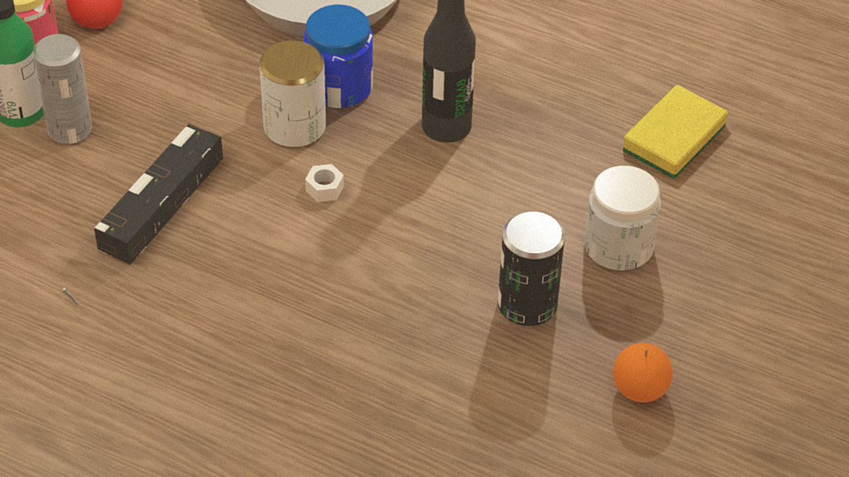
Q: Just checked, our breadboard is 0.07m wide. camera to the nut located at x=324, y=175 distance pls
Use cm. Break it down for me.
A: Physical span: about 4.3 cm
Endpoints: (306, 184), (343, 181)
Span in pixels = sqrt((343 - 306)^2 + (184 - 181)^2) = 37 px
Focal length: about 1990 px
Depth = focal length * physical span / span in pixels = 1990 * 4.3 / 37 = 231.3 cm
